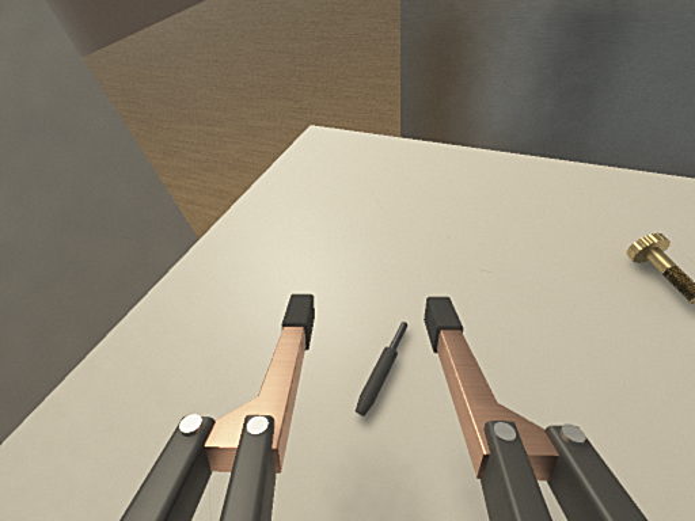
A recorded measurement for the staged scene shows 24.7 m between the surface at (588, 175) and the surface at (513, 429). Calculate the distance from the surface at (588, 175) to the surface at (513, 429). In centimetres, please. Roughly 24.7 centimetres. The 24.7 m figure must have the wrong number or unit.
